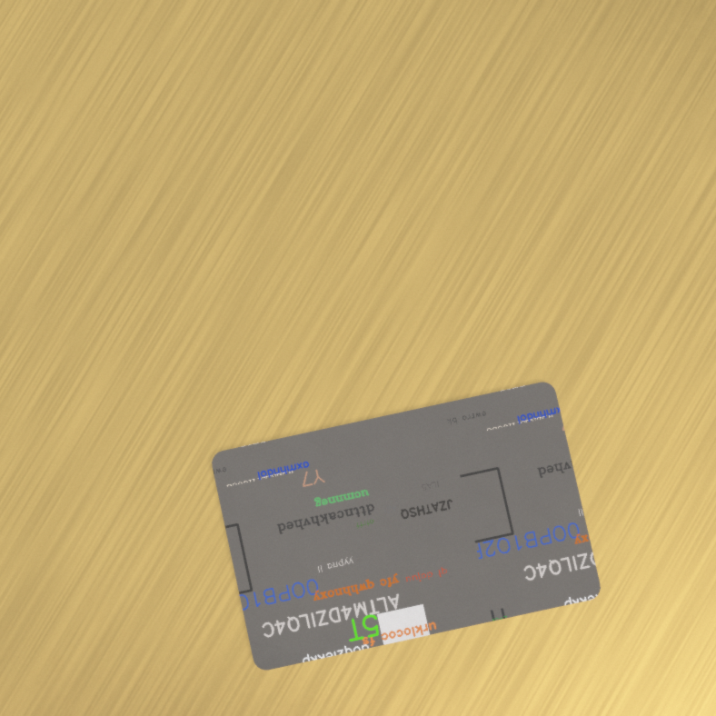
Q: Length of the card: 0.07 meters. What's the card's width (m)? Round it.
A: 0.04 meters
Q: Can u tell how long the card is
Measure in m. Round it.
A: 0.07 meters
